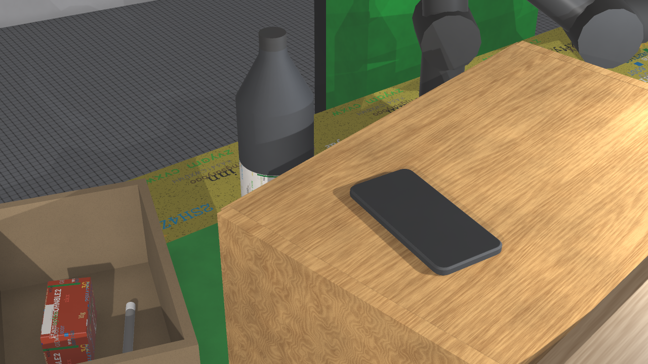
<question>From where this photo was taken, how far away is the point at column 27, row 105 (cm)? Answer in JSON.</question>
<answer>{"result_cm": 329.1}</answer>
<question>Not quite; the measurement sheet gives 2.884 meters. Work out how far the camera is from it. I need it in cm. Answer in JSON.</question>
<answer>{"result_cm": 288.4}</answer>
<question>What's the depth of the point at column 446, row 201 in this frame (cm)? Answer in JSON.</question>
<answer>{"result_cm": 71.4}</answer>
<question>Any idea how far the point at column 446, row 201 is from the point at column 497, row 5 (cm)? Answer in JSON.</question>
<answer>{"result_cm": 128.7}</answer>
